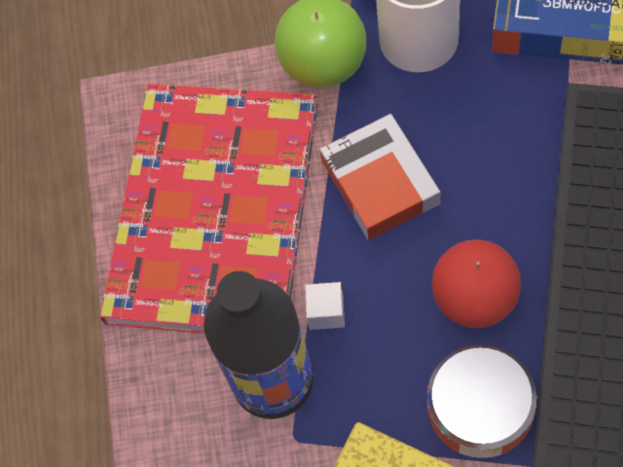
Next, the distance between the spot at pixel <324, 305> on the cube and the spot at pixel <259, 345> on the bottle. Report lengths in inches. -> roughly 5.9 inches
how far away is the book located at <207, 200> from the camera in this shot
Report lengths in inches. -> Looks like 42.8 inches.
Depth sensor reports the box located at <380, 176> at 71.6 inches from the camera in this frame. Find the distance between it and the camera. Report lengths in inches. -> I'll go with the given 71.6 inches.
